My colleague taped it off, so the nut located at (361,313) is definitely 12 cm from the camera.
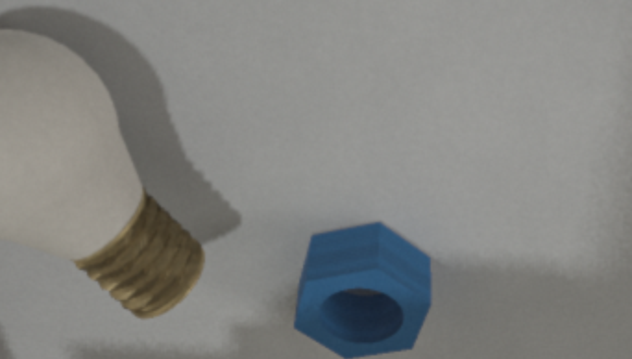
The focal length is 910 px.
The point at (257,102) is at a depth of 10.3 cm.
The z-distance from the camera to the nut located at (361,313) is 12 cm.
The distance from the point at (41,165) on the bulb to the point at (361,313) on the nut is 5 cm.
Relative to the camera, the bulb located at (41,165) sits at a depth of 8.6 cm.
